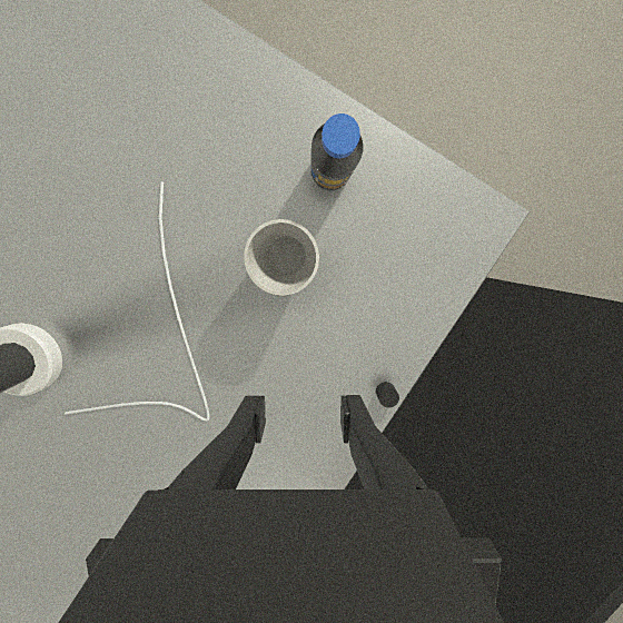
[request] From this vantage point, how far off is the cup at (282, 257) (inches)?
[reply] About 16.2 inches.
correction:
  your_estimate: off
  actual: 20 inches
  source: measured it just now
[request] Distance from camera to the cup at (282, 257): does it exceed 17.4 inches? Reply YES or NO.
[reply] YES.
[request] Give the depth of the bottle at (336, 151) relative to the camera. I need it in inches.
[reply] About 13.2 inches.
